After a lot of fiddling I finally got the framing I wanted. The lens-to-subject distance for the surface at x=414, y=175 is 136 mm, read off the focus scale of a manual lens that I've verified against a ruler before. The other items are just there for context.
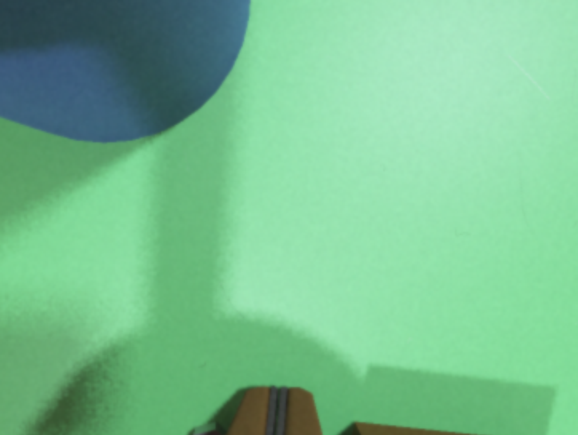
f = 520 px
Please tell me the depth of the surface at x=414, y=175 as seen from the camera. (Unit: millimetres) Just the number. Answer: 136
